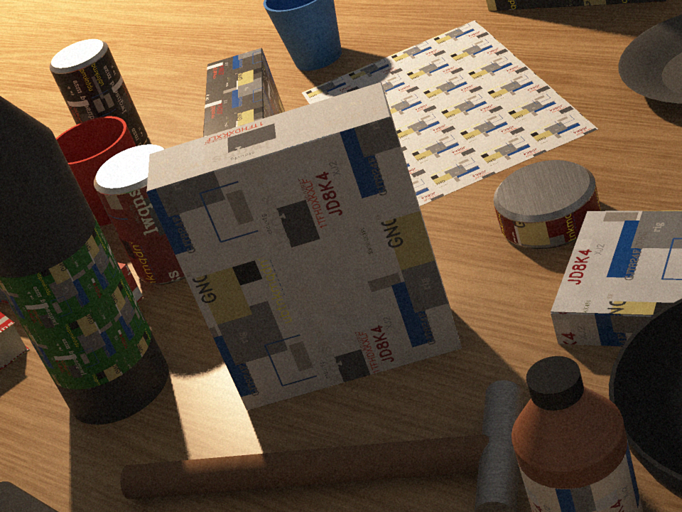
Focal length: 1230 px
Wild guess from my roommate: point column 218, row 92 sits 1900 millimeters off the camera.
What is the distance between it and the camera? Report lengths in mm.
1196 millimeters.
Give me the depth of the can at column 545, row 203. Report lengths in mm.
998 millimeters.
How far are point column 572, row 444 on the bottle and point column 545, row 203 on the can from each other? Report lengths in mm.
352 millimeters.
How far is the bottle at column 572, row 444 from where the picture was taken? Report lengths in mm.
680 millimeters.
